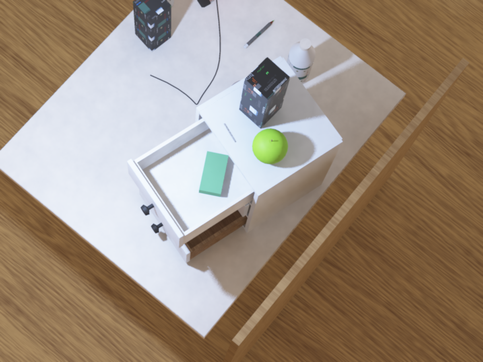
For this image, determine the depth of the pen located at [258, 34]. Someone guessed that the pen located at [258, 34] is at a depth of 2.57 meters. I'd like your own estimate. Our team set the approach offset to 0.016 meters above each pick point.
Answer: 2.99 meters
